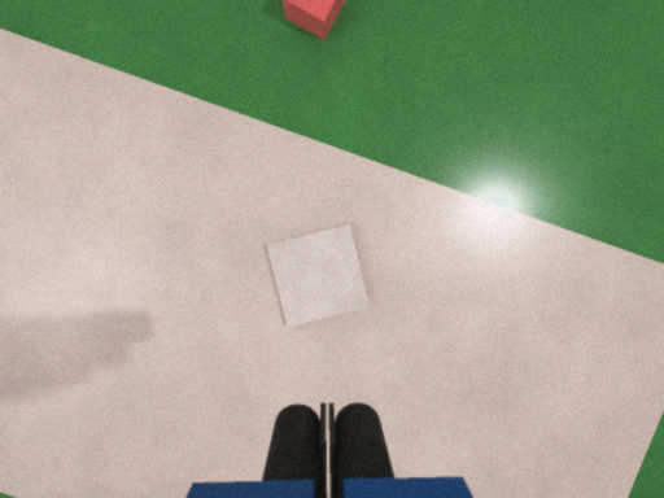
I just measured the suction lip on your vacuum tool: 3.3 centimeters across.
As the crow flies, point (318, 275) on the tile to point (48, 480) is 27.3 centimeters.
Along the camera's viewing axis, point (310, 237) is 34.5 centimeters out.
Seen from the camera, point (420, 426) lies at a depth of 36.3 centimeters.
